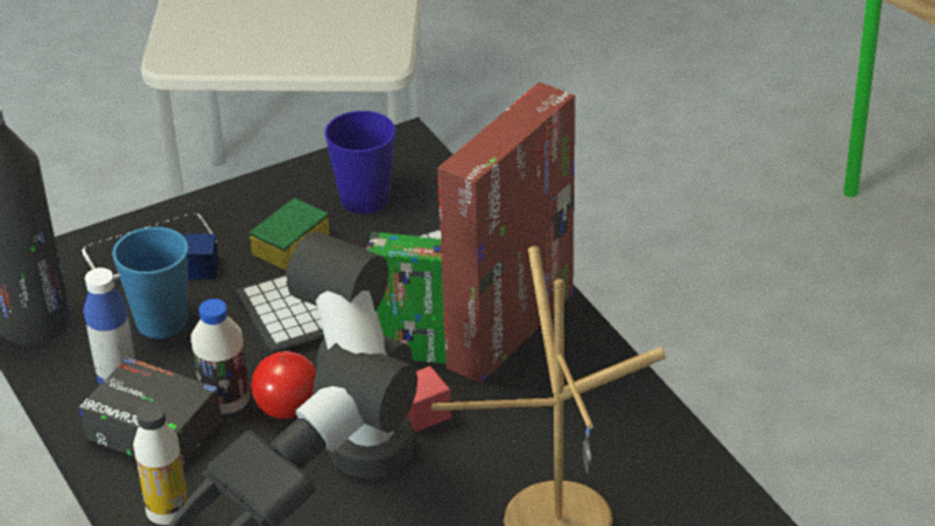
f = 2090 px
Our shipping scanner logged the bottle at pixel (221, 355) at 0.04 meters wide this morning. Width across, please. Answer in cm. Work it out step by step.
True size ≈ 4.0 cm, as given
There's nothing to calculate: the width is 4.0 cm.
